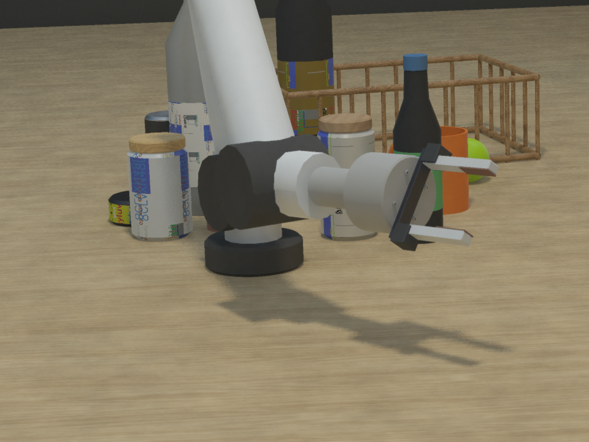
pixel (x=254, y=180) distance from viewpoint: 178 centimetres
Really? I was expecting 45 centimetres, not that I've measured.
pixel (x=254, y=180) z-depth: 178 centimetres
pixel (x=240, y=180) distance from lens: 180 centimetres
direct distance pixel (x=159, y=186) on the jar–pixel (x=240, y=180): 41 centimetres
